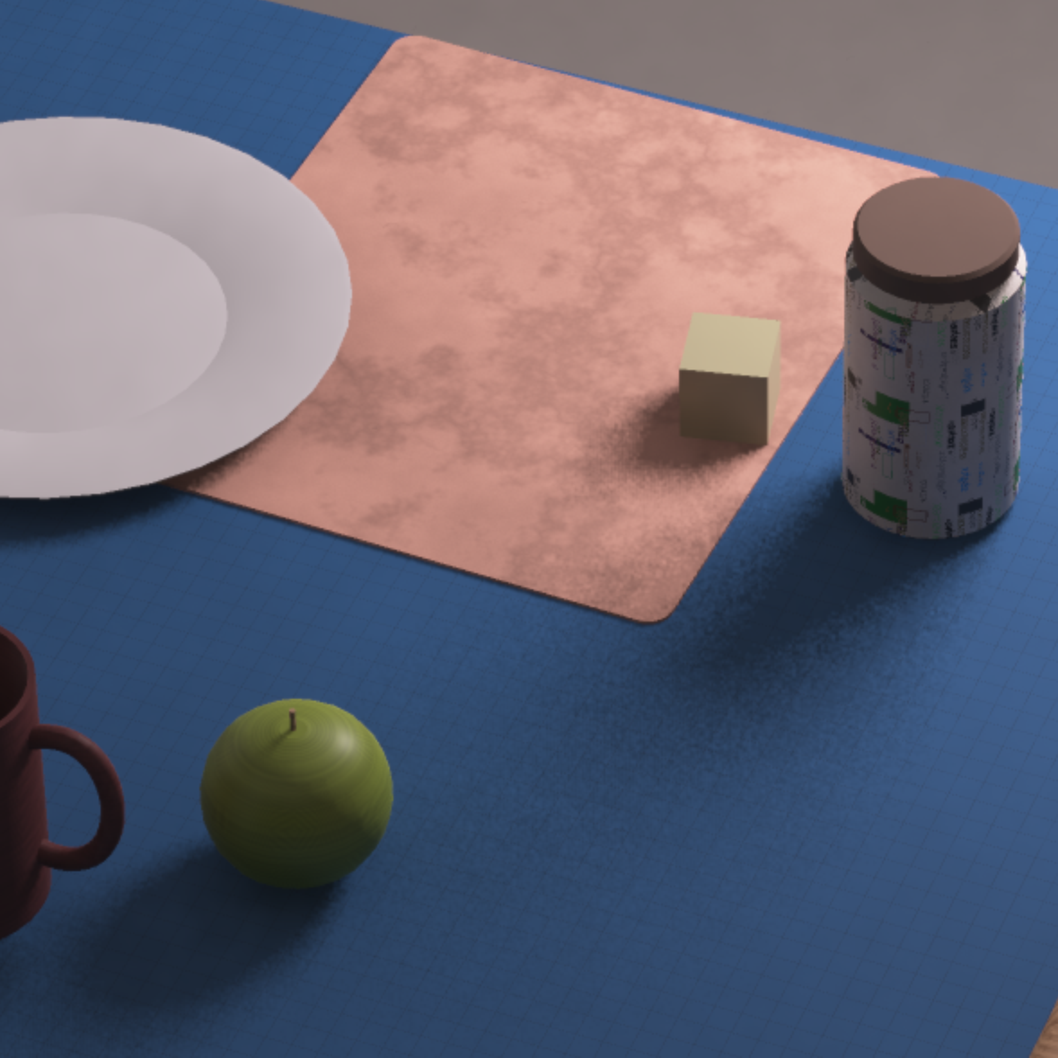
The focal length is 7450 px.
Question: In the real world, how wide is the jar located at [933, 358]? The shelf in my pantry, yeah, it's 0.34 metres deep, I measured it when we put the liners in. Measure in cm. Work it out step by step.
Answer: Depth ≈ 313.6 cm
Edges: (845, 356), (1023, 358)
Apparent size = √((1023 − 845)² + (358 − 356)²) = 178 px
Physical size = depth × apparent size / focal length = 313.6 × 178 / 7450 = 7.5 cm
